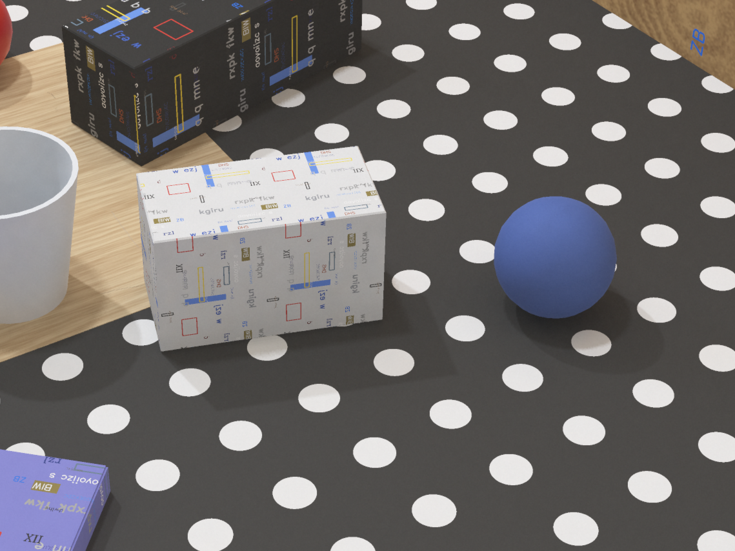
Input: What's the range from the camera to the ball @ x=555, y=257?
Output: 36.2 in
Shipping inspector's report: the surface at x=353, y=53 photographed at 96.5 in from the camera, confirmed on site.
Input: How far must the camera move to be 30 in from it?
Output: 66.5 in
